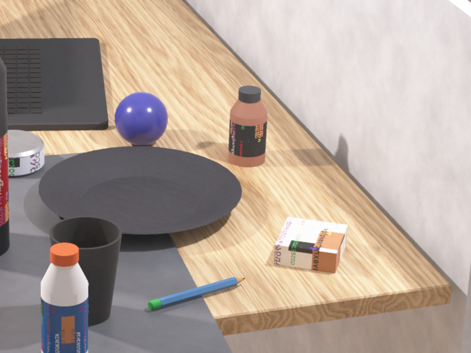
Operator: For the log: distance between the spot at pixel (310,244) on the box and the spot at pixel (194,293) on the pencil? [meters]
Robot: approx. 0.17 m
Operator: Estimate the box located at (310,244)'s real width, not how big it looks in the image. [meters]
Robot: approx. 0.08 m
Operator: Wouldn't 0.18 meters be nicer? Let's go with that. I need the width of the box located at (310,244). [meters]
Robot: approx. 0.08 m
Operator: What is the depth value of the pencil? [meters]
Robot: approx. 2.07 m
